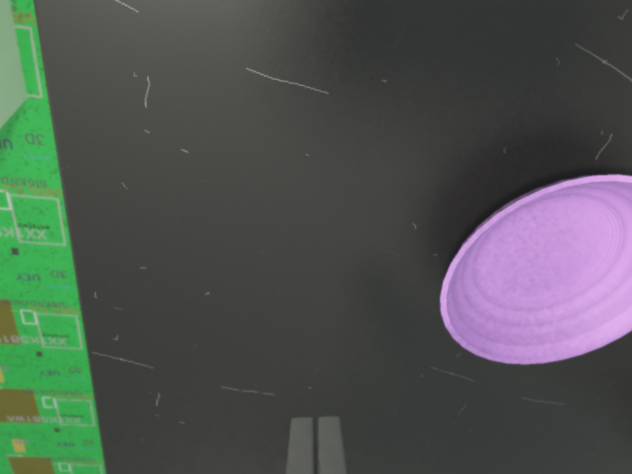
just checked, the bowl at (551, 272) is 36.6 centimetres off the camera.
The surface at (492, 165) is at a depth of 31.5 centimetres.
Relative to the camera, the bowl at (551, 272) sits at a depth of 36.6 centimetres.
